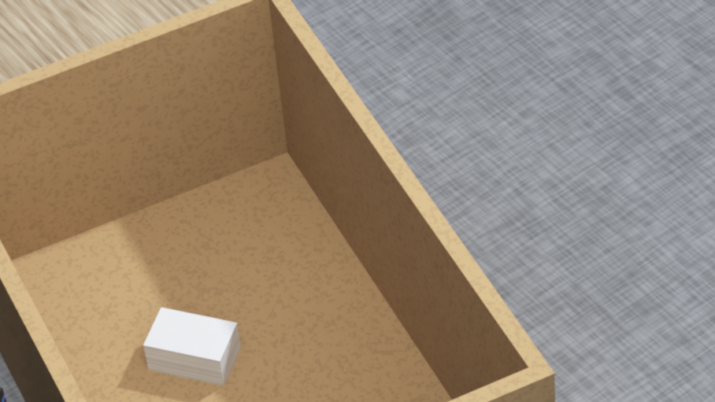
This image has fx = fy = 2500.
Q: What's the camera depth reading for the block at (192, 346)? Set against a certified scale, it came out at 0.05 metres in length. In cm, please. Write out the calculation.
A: Actual size ≈ 5.0 cm (your figure)
Endpoints: (147, 336), (236, 355)
Apparent size = √((236 − 147)² + (355 − 336)²) = 91 px
Depth = focal length × actual size ÷ apparent size = 2500 × 5.0 ÷ 91 = 137.4 cm
